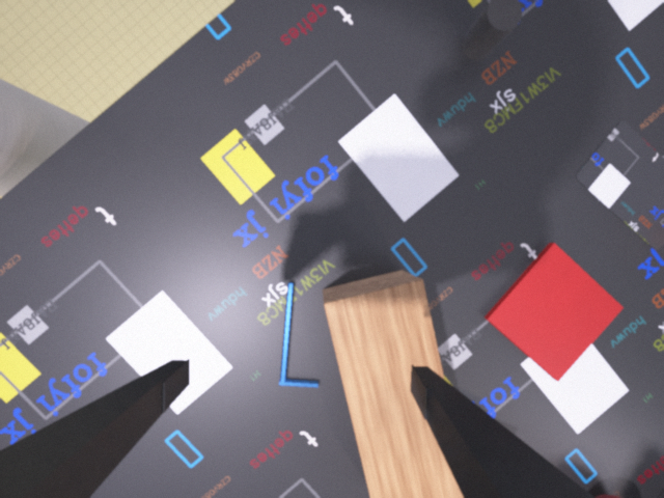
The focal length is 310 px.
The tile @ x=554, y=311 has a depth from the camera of 22.4 centimeters.
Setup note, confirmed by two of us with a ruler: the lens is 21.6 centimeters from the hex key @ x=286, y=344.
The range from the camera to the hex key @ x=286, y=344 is 21.6 centimeters.
